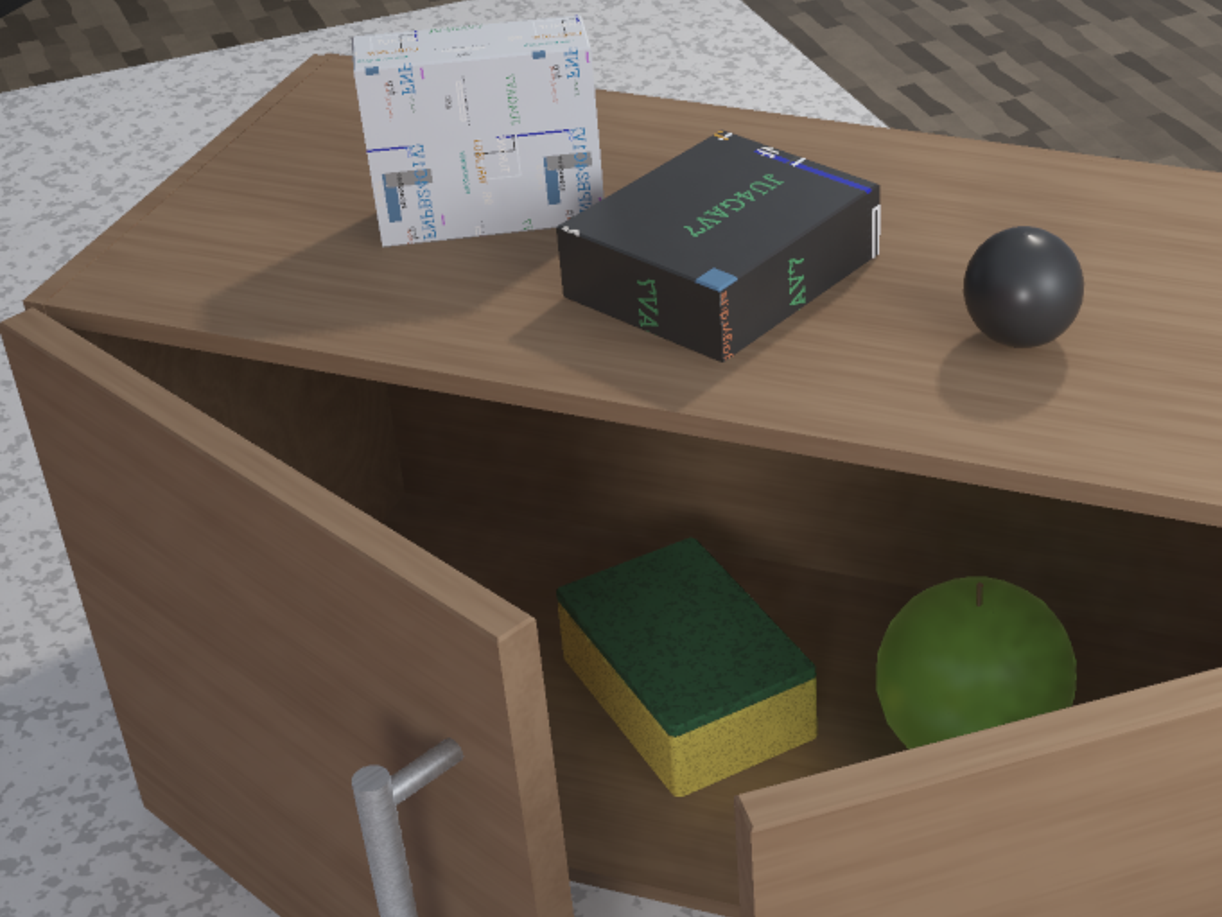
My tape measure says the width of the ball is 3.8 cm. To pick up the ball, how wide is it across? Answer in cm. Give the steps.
True size = 3.8 cm (given)
So the width is 3.8 cm.
